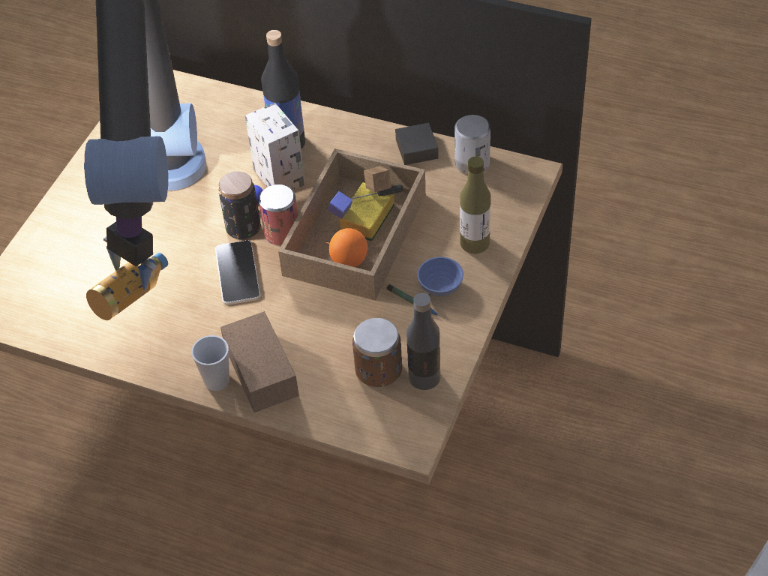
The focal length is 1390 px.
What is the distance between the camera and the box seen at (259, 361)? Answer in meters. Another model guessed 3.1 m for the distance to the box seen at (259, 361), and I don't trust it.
2.56
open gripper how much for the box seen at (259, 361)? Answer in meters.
0.09
